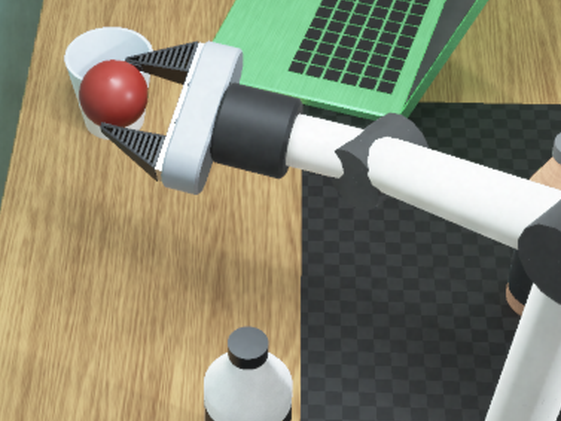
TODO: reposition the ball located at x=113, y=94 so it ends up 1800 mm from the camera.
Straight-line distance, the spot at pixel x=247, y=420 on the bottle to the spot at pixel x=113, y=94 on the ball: 278 mm.
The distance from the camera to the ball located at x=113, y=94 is 1139 mm.
